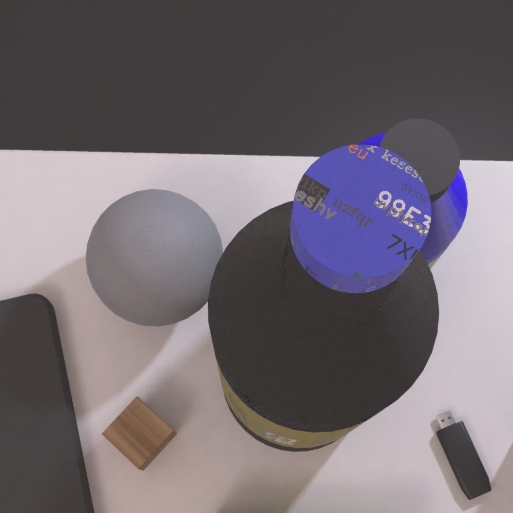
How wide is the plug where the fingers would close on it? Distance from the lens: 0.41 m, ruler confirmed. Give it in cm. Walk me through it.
Distance ≈ 41.0 cm (your figure)
Endpoints: (448, 460), (475, 448)
Apparent size = sqrt((475 - 448)^2 + (460 - 448)^2) = 30 px
Focal length ≈ 1010 px
Actual size = distance * apparent size / focal length = 41.0 * 30 / 1010 = 1.2 cm
